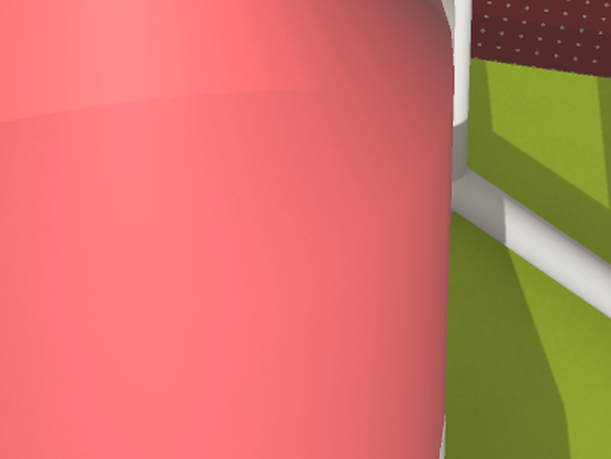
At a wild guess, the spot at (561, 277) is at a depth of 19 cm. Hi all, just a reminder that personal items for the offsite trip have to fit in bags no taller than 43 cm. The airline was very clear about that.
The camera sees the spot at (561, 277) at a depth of 83.3 cm.
